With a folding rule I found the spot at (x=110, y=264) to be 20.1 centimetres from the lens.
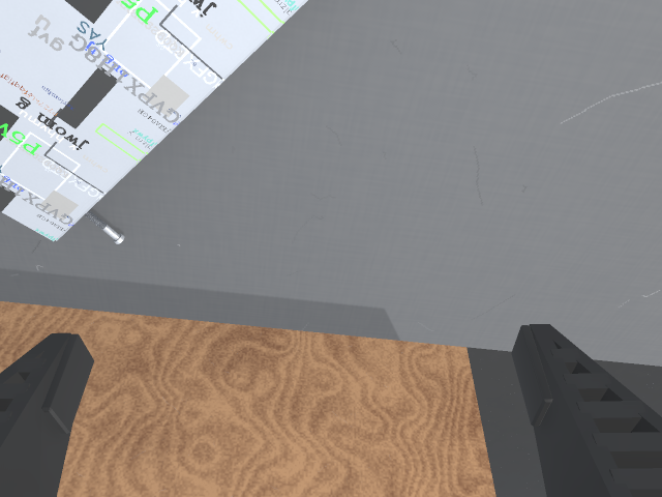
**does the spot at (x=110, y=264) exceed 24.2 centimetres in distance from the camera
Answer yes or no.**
No

